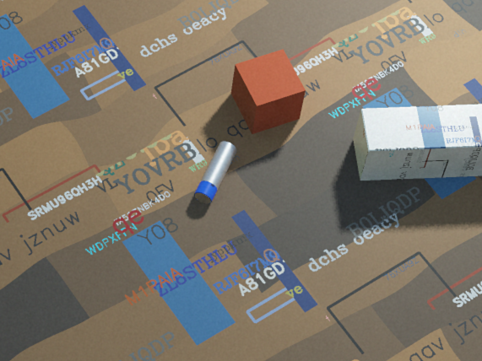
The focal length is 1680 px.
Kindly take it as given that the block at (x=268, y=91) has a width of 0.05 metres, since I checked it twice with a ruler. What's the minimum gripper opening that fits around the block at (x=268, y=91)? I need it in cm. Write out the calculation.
Physical span = 5.0 cm (from the question)
Answer: 5.0 cm
